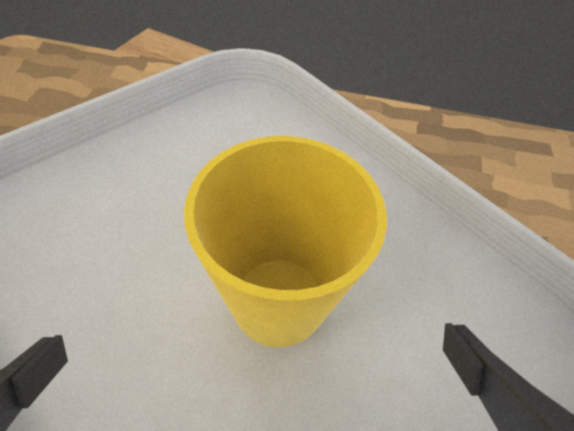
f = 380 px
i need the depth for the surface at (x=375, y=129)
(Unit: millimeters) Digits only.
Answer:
230
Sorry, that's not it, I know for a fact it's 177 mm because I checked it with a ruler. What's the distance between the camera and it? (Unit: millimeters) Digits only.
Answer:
177
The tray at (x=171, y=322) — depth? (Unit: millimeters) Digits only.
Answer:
136
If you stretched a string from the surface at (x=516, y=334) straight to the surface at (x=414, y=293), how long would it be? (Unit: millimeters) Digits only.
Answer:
38
